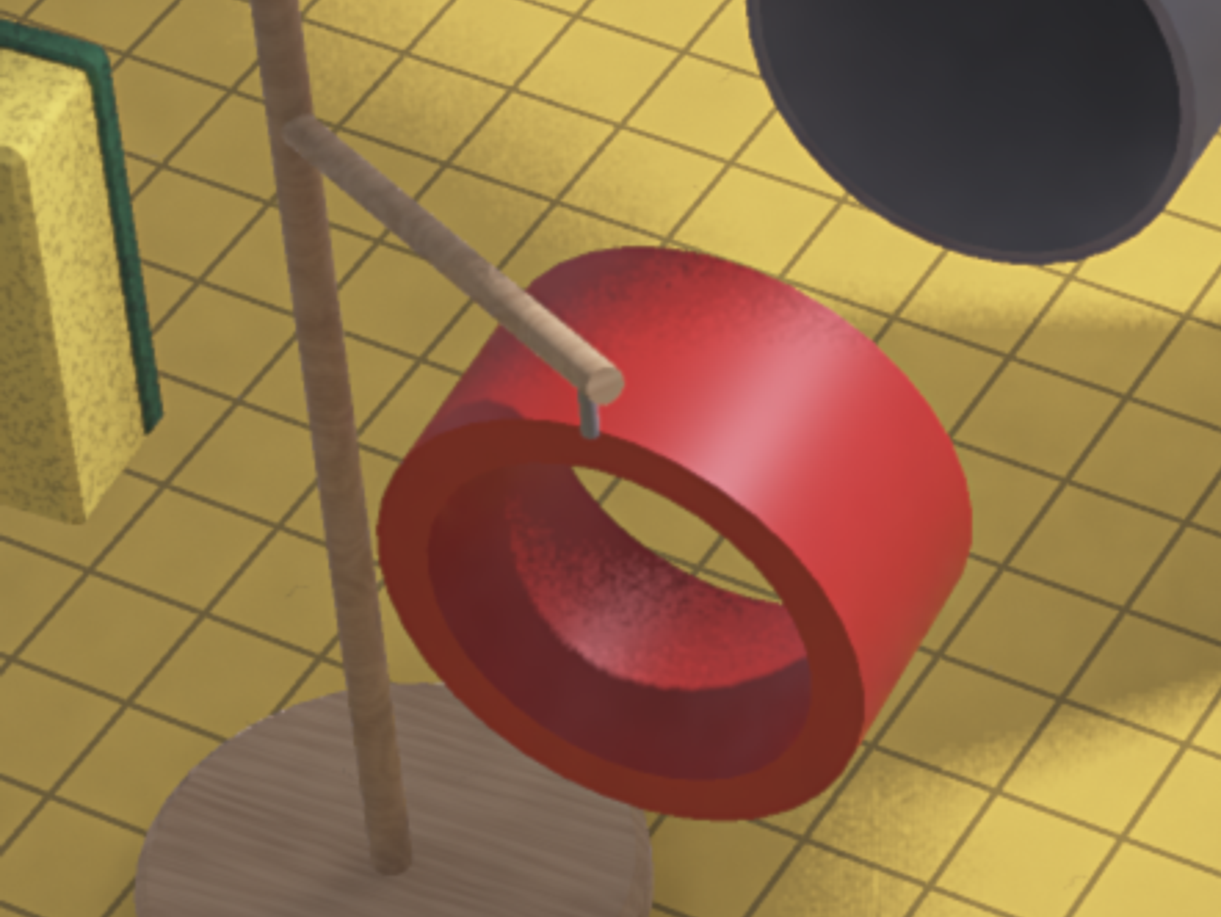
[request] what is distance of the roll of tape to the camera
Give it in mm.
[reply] 1177mm
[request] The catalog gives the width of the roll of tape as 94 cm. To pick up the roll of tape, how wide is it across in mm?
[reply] That 94 cm doesn't fit this picture. I'd estimate 94mm.
